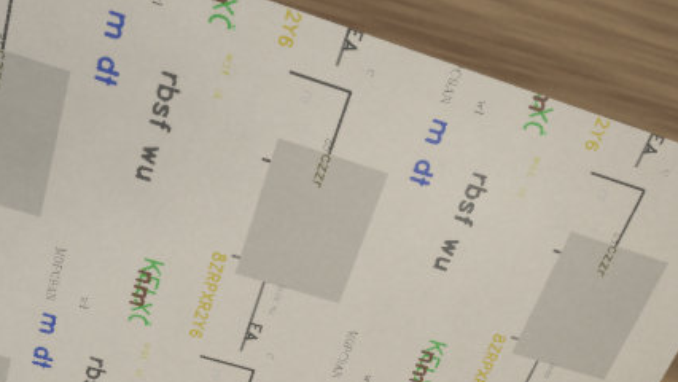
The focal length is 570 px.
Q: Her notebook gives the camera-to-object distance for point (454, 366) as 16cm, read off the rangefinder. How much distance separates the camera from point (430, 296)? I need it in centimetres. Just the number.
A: 15.4
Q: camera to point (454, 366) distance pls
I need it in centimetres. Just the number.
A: 16
